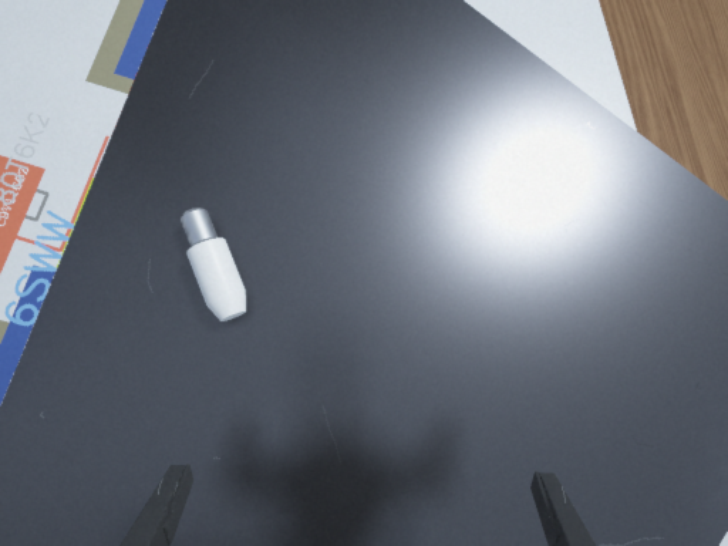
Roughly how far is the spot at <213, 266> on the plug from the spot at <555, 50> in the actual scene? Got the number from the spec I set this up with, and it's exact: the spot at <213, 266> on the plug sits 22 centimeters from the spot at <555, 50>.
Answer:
Straight line: 22 centimeters.
